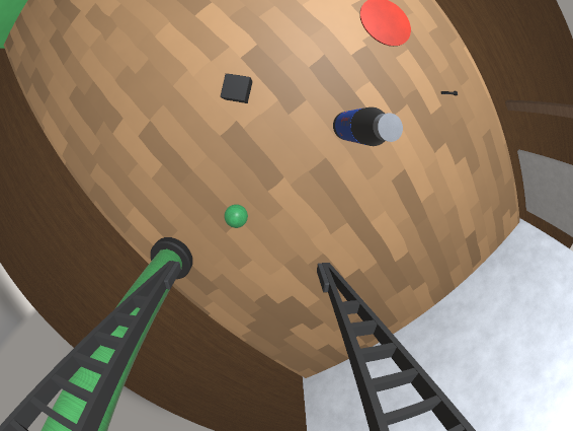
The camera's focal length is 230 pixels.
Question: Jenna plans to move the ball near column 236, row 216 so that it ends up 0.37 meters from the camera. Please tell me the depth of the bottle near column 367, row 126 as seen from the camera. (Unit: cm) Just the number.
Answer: 23.3

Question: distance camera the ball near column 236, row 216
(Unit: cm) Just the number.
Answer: 36.3

